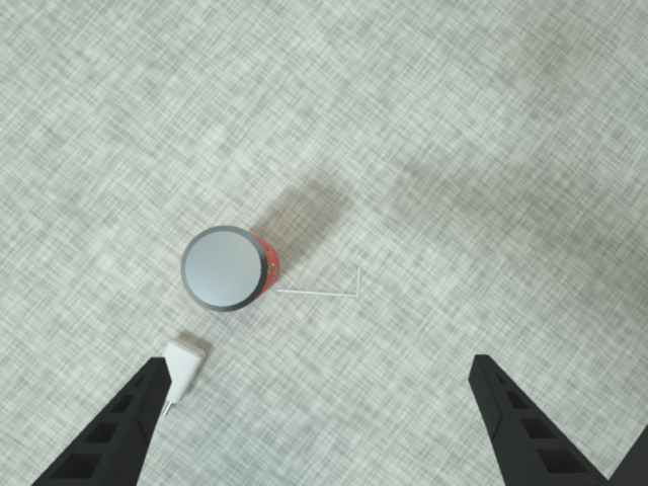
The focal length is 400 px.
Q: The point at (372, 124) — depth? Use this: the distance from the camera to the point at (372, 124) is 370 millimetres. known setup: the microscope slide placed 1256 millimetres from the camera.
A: 370 millimetres.
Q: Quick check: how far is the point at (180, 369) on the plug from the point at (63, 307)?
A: Approx. 118 millimetres.
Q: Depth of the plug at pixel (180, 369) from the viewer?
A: Approx. 333 millimetres.
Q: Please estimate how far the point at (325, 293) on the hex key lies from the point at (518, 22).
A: Approx. 313 millimetres.
